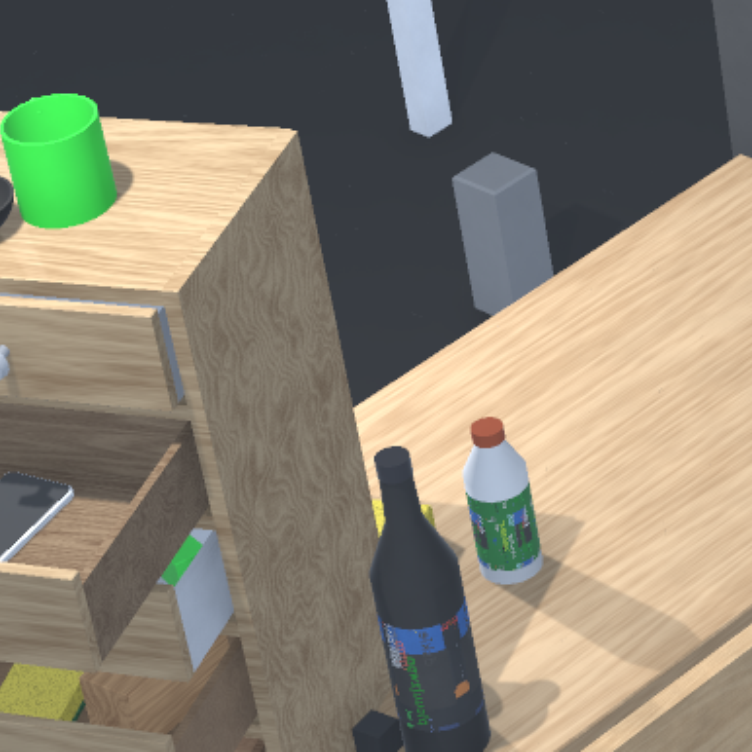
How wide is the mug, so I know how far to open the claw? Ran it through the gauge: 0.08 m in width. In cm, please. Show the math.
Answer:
Real size ≈ 8.0 cm (given)
Answer: 8.0 cm
